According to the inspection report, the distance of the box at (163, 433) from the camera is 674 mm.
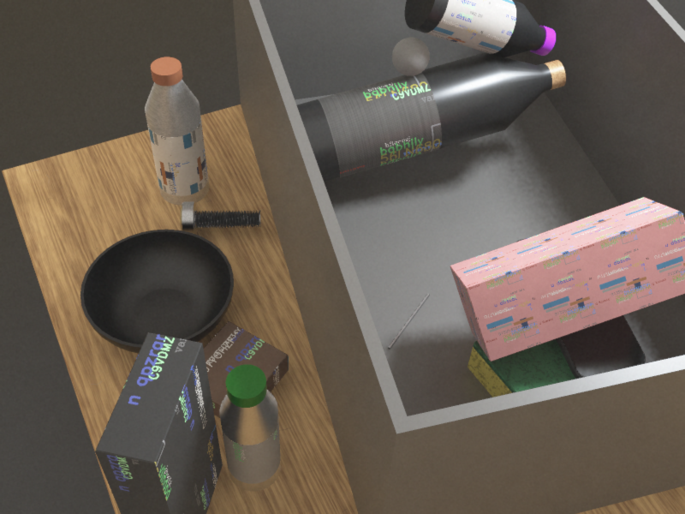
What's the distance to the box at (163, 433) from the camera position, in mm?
674 mm
